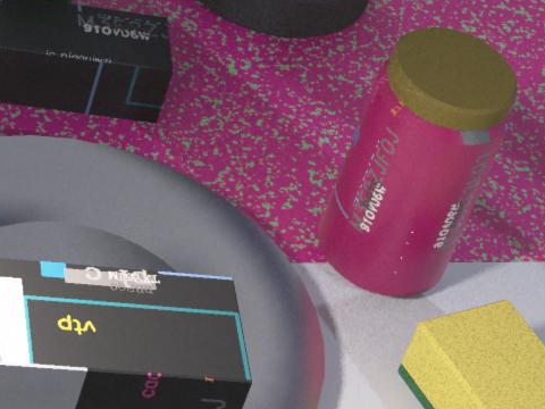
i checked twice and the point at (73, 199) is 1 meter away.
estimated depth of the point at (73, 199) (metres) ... 1
